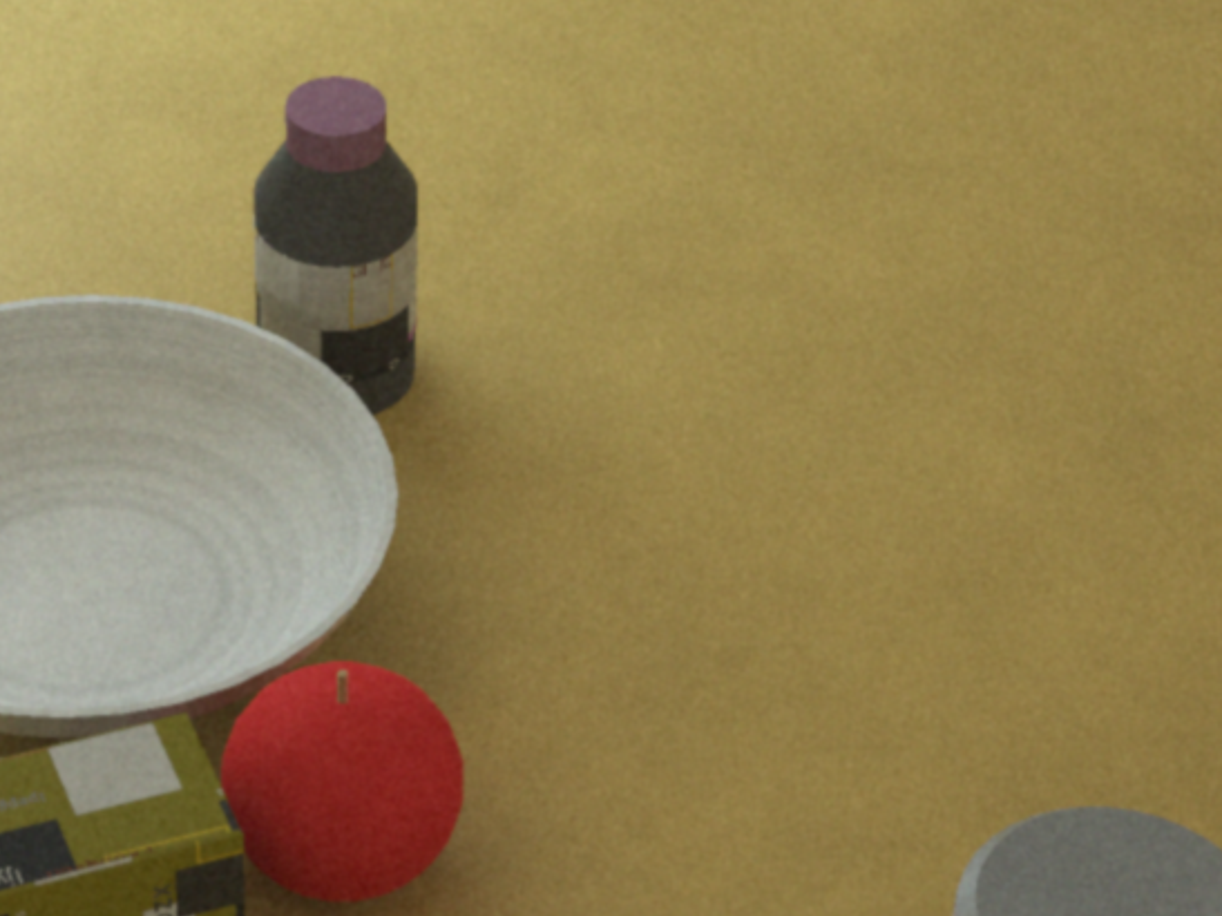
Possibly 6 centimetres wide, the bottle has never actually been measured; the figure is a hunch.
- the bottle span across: 5 centimetres.
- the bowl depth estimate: 114 centimetres.
